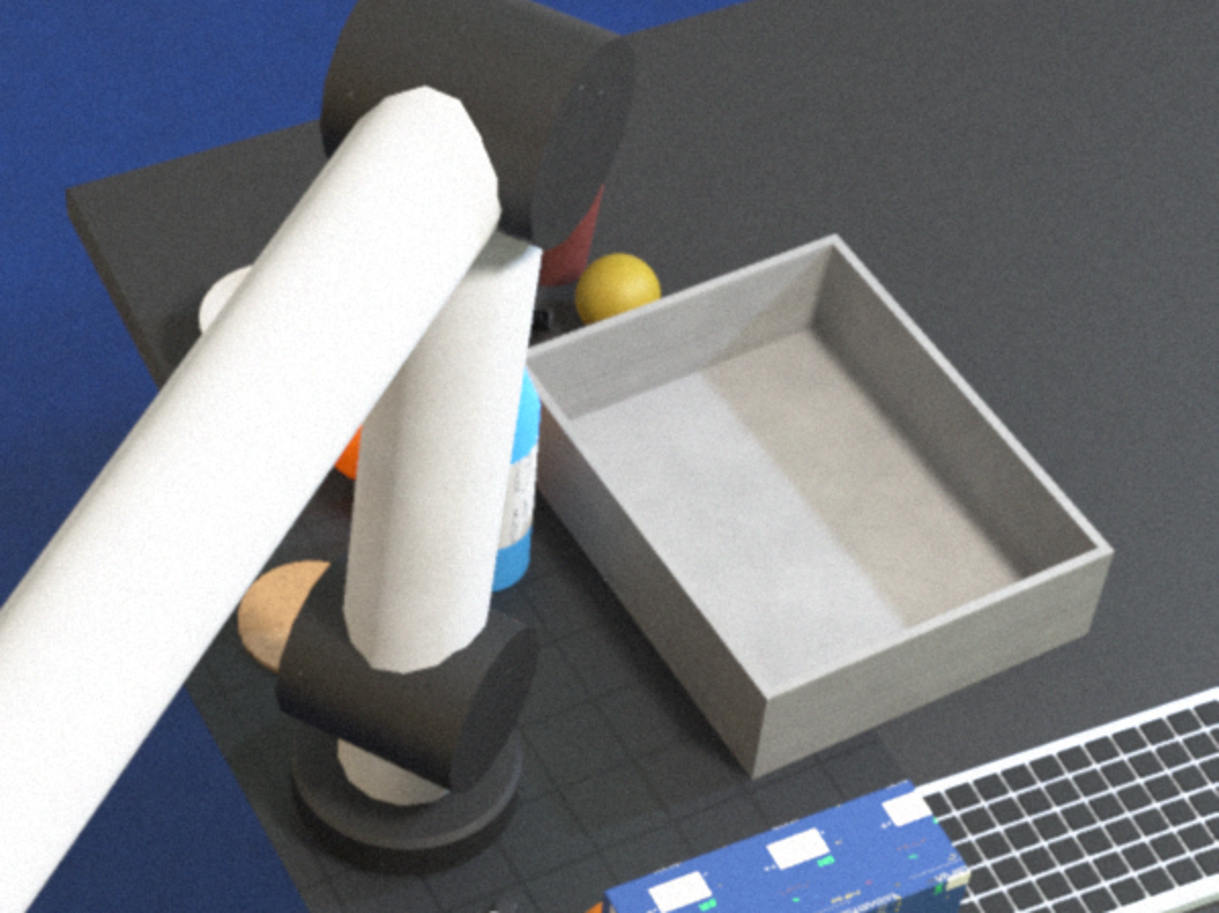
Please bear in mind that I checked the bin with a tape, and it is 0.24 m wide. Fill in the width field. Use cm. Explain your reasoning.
True size = 24.0 cm (from the question)
There's nothing to calculate: the width is 24.0 cm.
